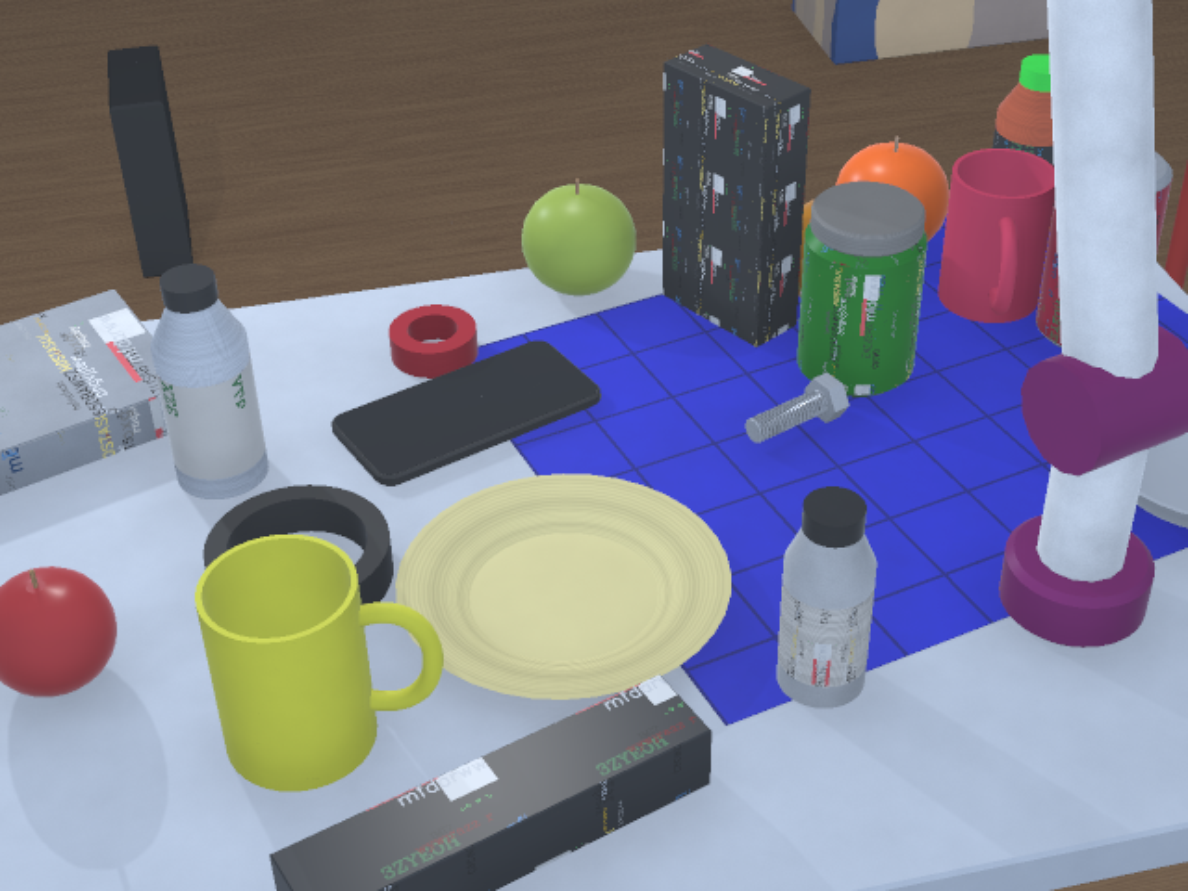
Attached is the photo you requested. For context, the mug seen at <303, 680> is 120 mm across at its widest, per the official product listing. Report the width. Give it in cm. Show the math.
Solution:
Actual size ≈ 12.0 cm (your figure)
Answer: 12.0 cm
